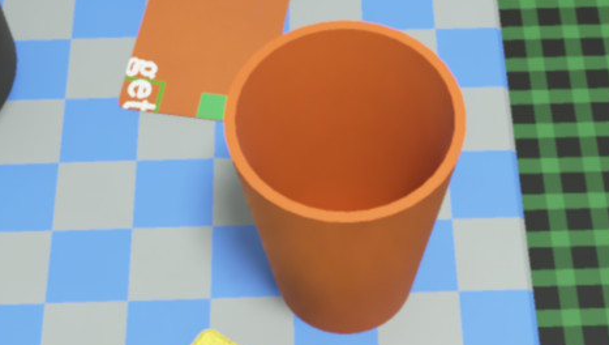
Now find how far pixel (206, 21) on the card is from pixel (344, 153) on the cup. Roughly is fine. 4 inches.
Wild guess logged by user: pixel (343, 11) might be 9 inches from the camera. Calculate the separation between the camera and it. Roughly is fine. 19 inches.
